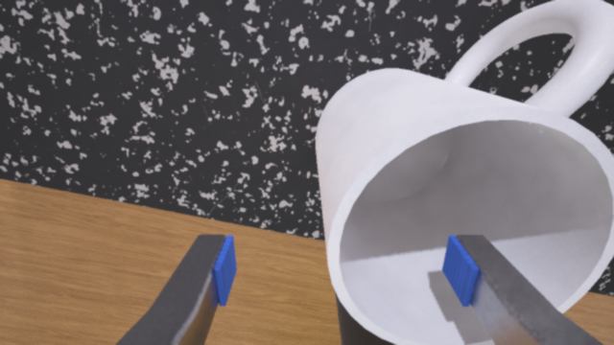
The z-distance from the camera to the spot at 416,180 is 17.7cm.
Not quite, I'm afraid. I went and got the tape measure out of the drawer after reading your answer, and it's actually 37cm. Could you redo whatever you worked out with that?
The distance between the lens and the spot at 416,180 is 37cm.
